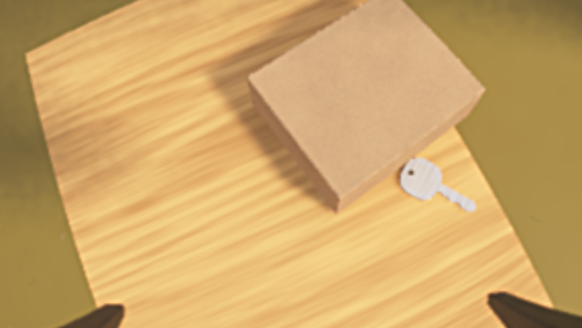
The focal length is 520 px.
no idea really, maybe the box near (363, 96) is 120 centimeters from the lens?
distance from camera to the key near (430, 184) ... 33.5 centimeters
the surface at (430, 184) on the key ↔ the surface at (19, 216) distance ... 28.9 centimeters
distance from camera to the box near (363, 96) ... 31.2 centimeters
